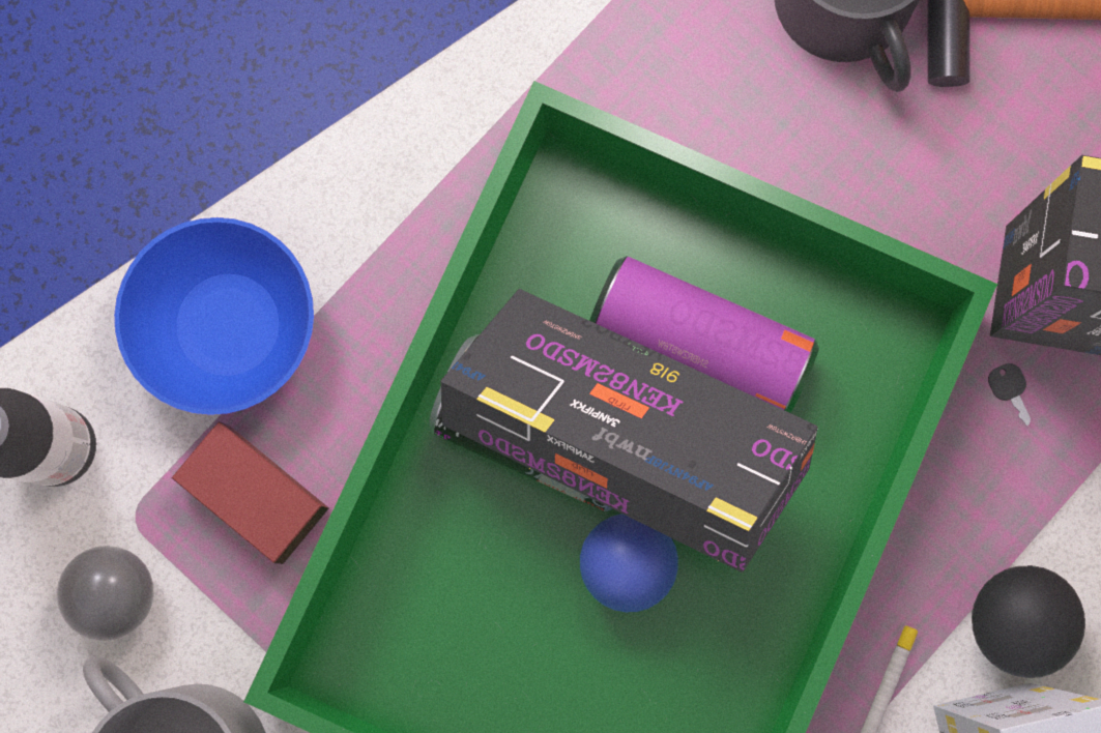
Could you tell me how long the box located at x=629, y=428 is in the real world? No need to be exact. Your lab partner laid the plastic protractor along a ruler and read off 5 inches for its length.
8 inches.
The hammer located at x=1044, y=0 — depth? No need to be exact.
47 inches.
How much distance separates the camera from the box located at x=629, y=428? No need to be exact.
42 inches.
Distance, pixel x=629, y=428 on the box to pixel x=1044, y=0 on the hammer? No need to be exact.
15 inches.
